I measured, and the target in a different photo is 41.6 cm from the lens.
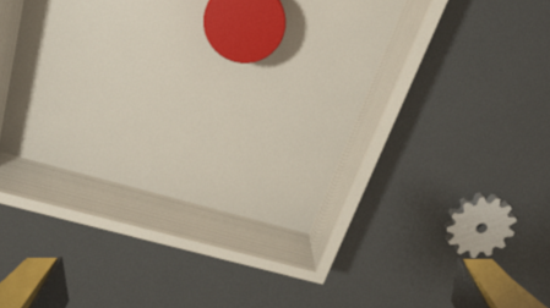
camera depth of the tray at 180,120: 35.3 cm
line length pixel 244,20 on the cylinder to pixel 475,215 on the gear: 21.6 cm
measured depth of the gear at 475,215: 38.8 cm
